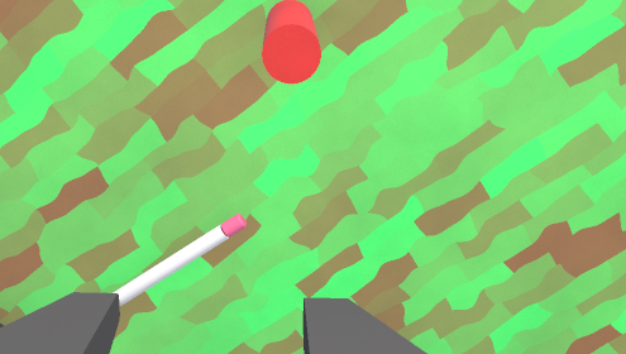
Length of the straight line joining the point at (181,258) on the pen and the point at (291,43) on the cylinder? That's roughly 15.5 centimetres.
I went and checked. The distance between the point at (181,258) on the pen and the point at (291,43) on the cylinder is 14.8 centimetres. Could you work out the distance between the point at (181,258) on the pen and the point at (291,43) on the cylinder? That's given as 14.8 centimetres.
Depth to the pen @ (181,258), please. That's 39.3 centimetres.
